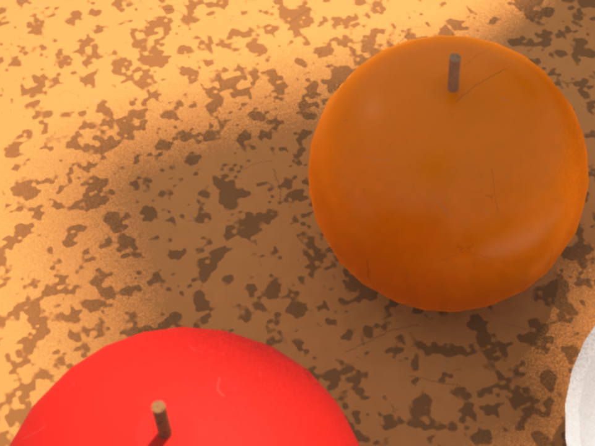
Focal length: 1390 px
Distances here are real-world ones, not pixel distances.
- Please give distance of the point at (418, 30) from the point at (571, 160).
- 4.1 in
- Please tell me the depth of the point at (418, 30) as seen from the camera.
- 16 in
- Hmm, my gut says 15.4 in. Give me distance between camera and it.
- 16 in
